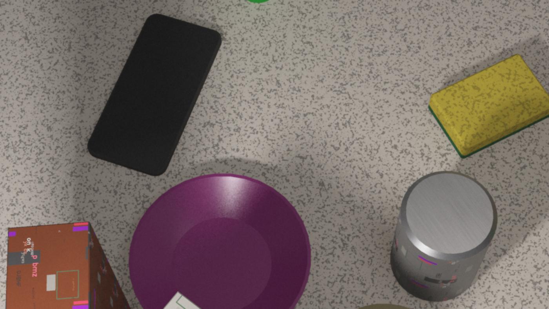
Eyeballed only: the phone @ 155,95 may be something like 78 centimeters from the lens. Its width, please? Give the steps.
Depth ≈ 98.2 cm
Opposite edges: (118, 77), (192, 110)
Apparent span = √((192 - 118)² + (110 - 77)²) = 81 px
Focal length ≈ 1070 px
Real span = depth · apparent span / focal length = 98.2 · 81 / 1070 = 7.4 cm
